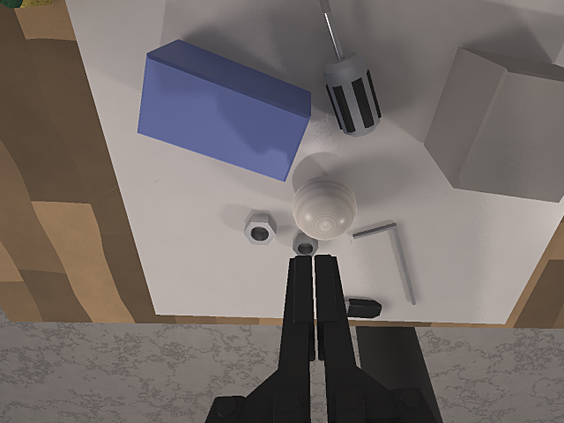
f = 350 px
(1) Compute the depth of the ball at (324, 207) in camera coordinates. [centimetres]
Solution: The ball at (324, 207) sits about 19.5 cm away.
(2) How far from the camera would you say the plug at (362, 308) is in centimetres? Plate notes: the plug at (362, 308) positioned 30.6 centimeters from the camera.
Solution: The answer is 30.6 cm.
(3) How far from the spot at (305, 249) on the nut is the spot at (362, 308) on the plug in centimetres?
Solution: It comes to 8.2 cm.
